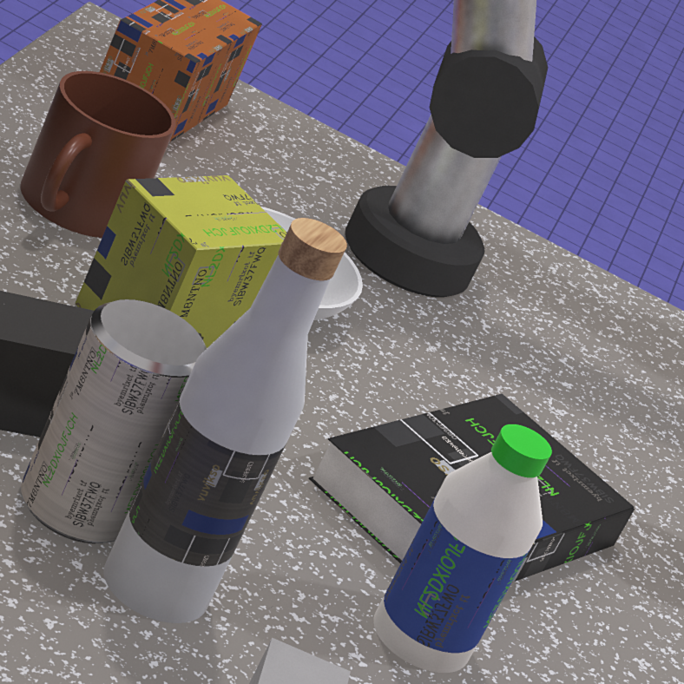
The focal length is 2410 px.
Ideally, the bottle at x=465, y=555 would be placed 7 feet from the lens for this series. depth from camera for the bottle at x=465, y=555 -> 4 feet.
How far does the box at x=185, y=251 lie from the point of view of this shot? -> 5 feet.
